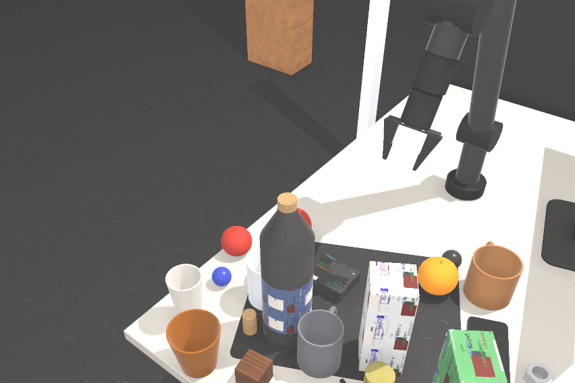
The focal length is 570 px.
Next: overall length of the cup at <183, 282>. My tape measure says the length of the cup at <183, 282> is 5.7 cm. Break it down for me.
Actual span = 5.7 cm (from the question)
So the length is 5.7 cm.
